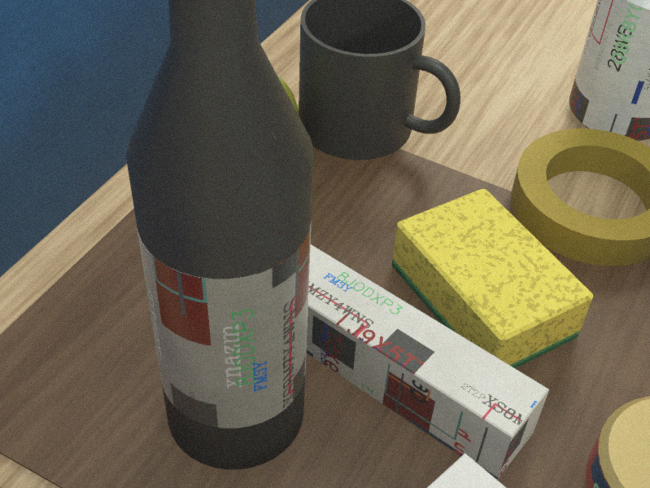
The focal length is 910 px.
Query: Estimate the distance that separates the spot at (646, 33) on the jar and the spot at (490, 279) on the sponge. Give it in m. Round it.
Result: 0.23 metres.
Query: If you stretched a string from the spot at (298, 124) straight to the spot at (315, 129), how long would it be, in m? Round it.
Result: 0.3 metres.
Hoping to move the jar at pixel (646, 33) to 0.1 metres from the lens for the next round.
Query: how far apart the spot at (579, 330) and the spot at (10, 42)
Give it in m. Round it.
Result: 0.61 metres.
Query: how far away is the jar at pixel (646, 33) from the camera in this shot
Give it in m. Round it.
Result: 0.62 metres.
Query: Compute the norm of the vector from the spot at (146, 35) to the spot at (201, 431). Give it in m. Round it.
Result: 0.71 metres.
